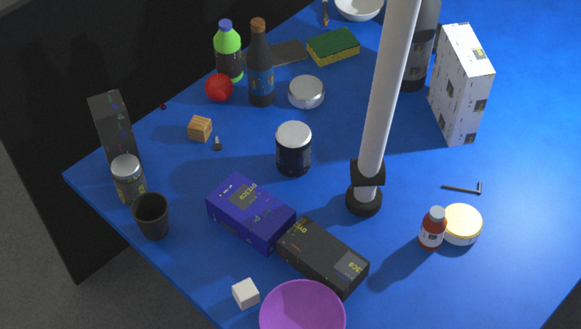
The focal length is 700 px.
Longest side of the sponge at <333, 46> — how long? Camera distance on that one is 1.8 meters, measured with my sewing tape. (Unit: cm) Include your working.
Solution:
Distance from the camera ≈ 180.0 cm (as stated)
Opposite edges: (309, 54), (355, 38)
Apparent size = √((355 - 309)² + (54 - 38)²) = 49 px
Actual size = distance from the camera · apparent size / focal length = 180.0 · 49 / 700 = 12.6 cm
